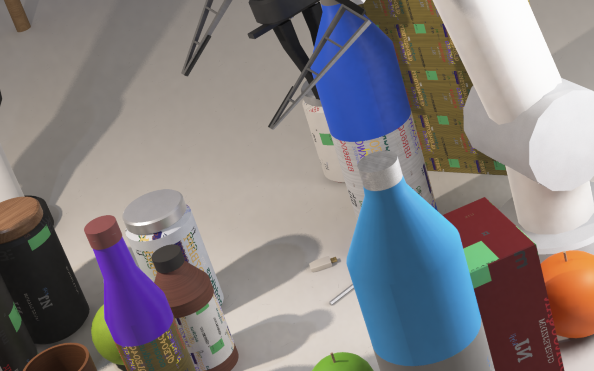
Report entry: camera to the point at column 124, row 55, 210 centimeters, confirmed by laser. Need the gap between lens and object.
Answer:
210 centimeters
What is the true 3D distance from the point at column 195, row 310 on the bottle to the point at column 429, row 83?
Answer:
40 centimeters
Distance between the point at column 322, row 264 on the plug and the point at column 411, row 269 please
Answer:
47 centimeters
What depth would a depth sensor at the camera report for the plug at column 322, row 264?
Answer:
137 centimeters
